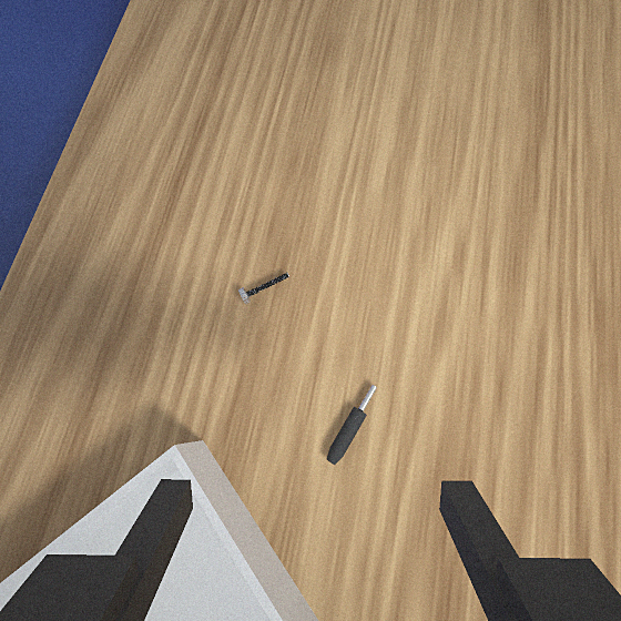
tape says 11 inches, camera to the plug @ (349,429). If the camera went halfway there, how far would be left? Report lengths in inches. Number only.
5.5
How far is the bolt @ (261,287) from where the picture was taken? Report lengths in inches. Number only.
12.6
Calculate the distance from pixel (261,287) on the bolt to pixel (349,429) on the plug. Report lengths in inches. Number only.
5.4
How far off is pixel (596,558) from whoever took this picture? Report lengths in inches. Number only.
10
